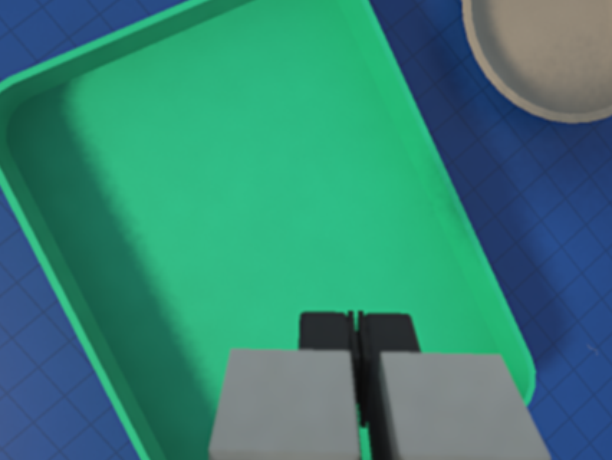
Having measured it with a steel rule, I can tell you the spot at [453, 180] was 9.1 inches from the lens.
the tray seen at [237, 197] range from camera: 8.5 inches
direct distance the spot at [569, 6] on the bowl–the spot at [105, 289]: 7.6 inches
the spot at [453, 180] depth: 9.1 inches
